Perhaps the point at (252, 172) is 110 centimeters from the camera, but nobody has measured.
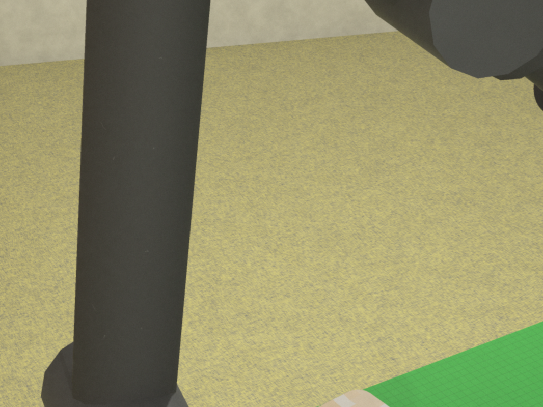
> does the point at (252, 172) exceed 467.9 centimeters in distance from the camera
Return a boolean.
false
